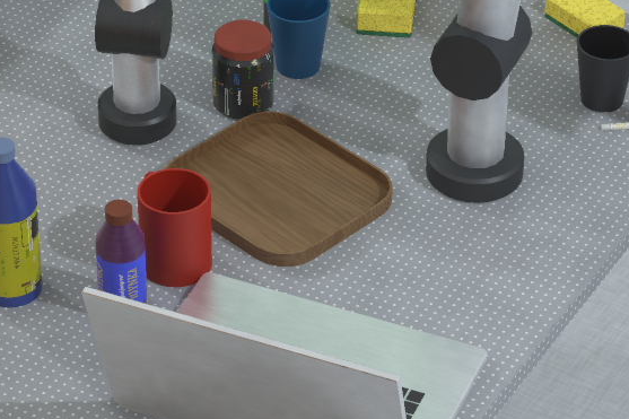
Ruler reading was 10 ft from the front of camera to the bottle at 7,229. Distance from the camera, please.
10 ft
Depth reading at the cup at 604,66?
11 ft
